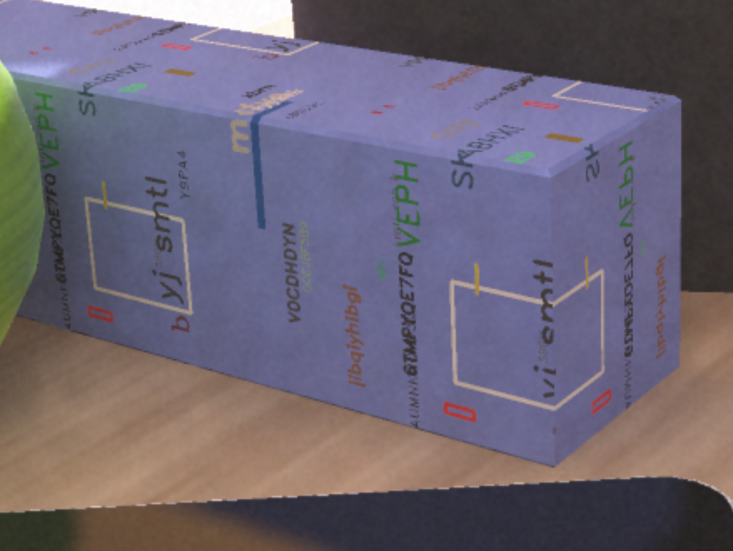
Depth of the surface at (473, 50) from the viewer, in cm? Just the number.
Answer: 31
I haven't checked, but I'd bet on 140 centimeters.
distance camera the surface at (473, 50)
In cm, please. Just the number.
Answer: 31
